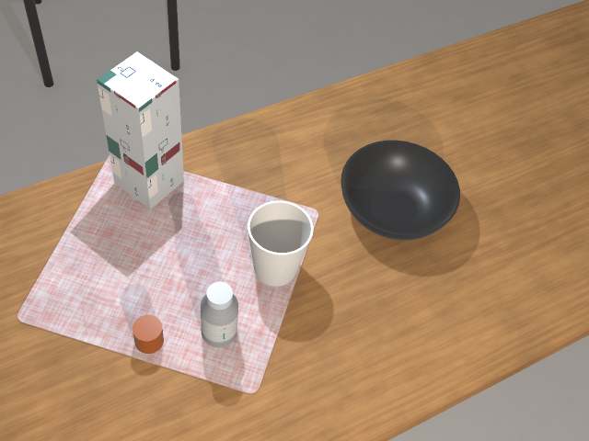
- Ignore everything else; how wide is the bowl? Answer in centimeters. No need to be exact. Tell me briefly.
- Maybe 16 centimeters.
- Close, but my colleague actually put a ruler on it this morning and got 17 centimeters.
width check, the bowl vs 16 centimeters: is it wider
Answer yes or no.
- Yes
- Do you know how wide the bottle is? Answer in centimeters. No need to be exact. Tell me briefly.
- 5 centimeters
